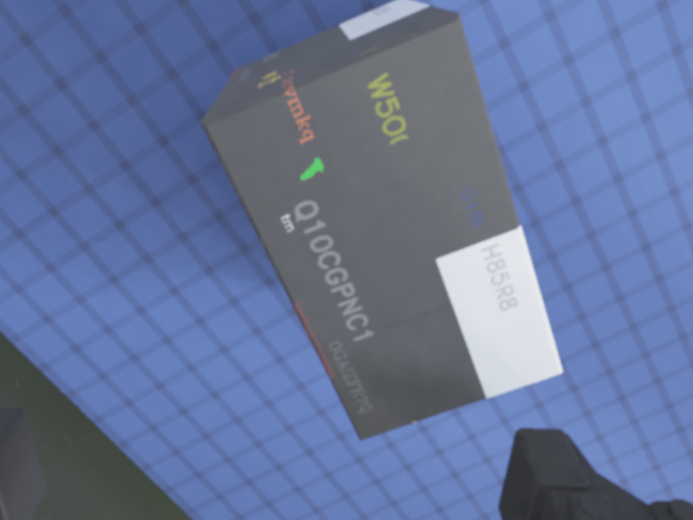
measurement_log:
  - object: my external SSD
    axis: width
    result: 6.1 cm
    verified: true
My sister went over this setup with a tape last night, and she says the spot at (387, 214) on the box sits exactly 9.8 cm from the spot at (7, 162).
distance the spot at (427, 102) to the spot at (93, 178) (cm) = 9.1
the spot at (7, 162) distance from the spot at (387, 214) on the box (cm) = 9.8
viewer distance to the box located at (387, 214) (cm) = 9.2
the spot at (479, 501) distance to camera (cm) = 19.6
